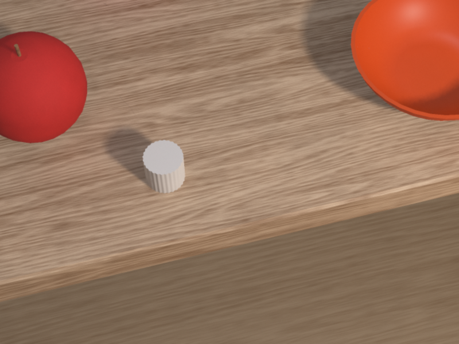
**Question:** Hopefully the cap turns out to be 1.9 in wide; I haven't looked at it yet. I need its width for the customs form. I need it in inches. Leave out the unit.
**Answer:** 1

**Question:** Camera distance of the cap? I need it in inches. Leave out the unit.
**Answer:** 22.3

